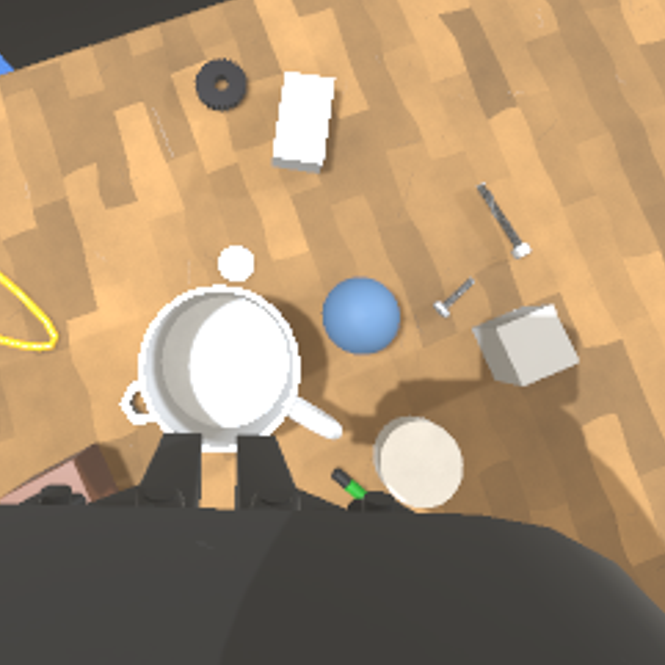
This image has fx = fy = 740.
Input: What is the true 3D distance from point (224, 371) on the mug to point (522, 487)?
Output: 20.6 cm.
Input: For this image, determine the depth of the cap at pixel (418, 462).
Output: 49.8 cm.
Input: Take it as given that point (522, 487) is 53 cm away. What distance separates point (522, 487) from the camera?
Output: 53 cm.
